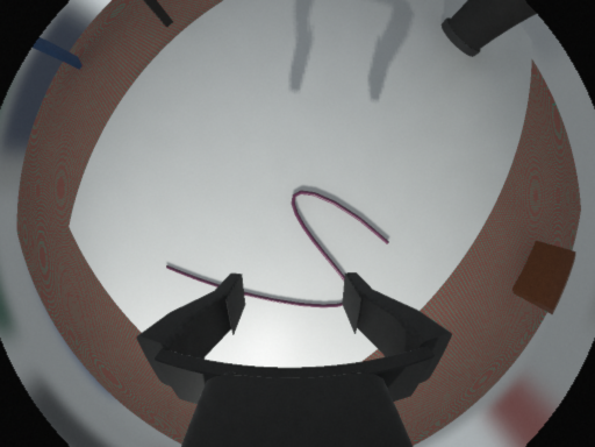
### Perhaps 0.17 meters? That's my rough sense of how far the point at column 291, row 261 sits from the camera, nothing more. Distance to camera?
0.217 meters

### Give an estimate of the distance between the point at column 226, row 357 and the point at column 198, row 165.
0.272 meters

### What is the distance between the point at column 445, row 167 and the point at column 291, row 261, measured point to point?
0.232 meters

